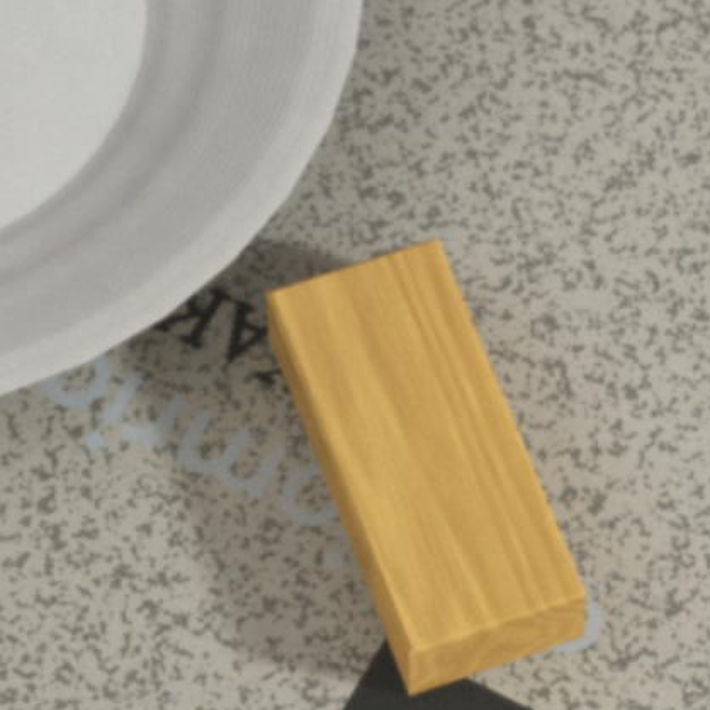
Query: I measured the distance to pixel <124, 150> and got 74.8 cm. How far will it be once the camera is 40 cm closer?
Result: 34.8 cm
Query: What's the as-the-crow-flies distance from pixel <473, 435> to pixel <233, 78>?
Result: about 7.2 cm
